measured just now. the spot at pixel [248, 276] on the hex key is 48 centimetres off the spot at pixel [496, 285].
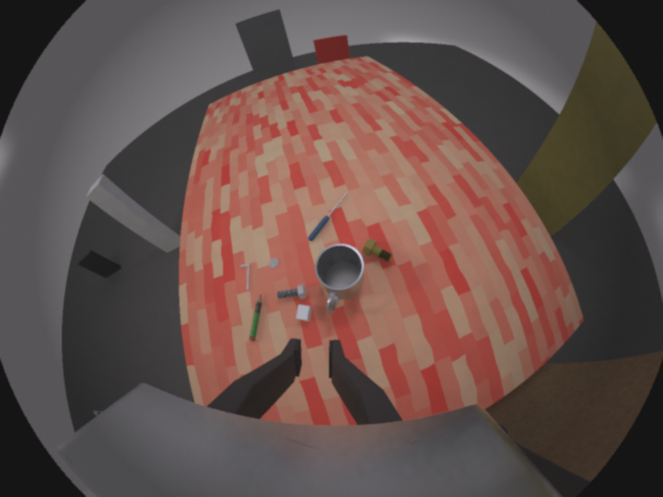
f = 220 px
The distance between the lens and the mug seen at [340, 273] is 37.6 centimetres.
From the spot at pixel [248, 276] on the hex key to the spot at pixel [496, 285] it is 48 centimetres.
